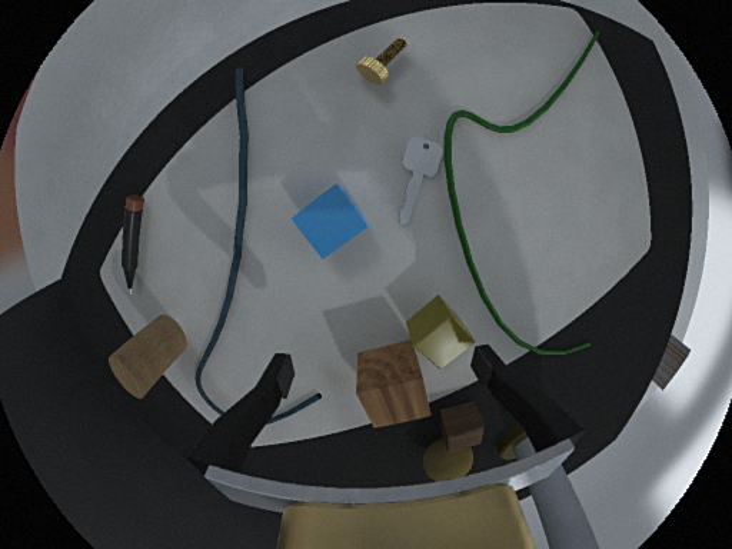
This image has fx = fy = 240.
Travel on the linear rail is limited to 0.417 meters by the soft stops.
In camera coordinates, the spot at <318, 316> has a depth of 0.167 meters.
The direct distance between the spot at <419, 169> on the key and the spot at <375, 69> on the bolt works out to 0.066 meters.
